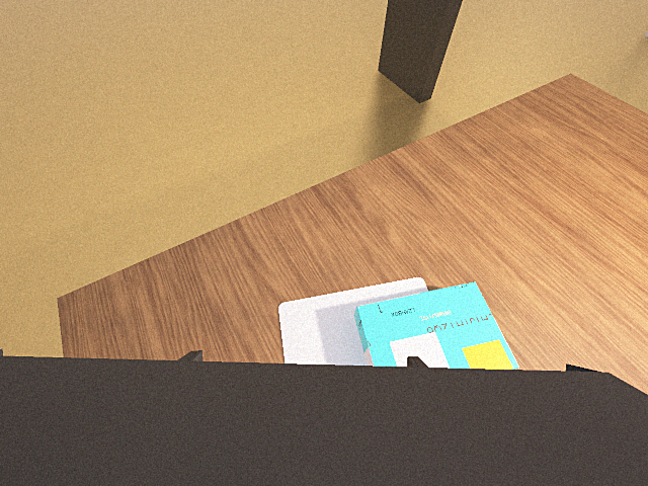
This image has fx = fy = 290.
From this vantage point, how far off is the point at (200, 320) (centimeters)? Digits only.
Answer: 39.1
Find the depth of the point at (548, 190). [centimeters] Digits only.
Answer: 50.5
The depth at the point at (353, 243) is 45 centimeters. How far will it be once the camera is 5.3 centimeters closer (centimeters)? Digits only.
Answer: 39.7
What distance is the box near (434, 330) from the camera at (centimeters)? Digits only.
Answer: 34.1
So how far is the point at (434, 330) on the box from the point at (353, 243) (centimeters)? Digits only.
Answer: 17
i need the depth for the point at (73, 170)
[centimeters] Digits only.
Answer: 140.4
